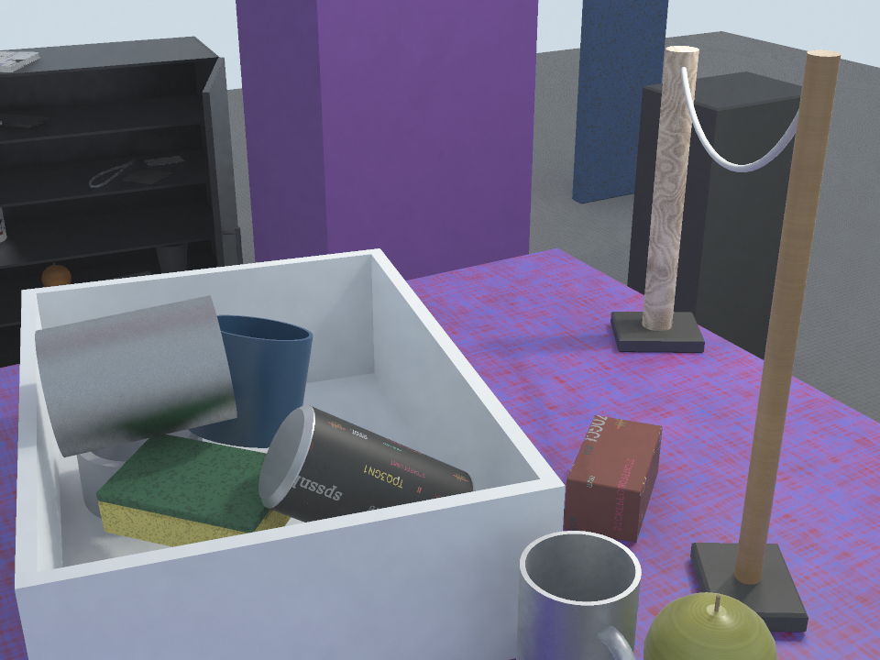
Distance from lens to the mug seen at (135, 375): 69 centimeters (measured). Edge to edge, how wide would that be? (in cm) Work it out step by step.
Depth = 69.0 cm (as stated)
Edges: (44, 395), (225, 355)
Apparent span = √((225 − 44)² + (395 − 355)²) = 185 px
Focal length ≈ 1120 px
Actual span = depth × apparent span / focal length = 69.0 × 185 / 1120 = 11.4 cm
